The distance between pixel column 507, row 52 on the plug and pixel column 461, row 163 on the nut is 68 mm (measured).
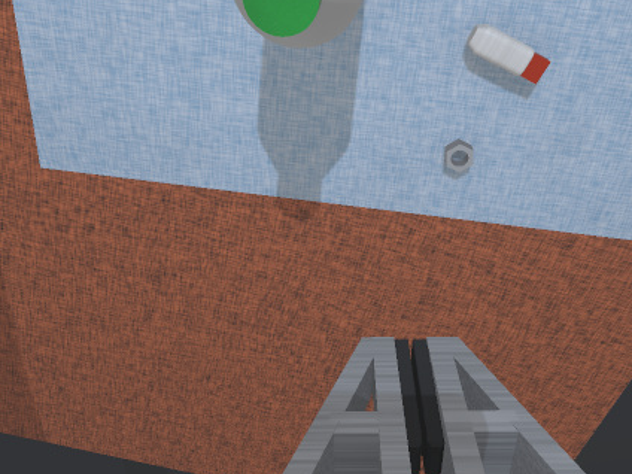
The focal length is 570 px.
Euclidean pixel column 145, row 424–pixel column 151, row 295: 133 mm
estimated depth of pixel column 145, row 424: 476 mm
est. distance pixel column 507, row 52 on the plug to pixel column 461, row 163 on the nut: 68 mm
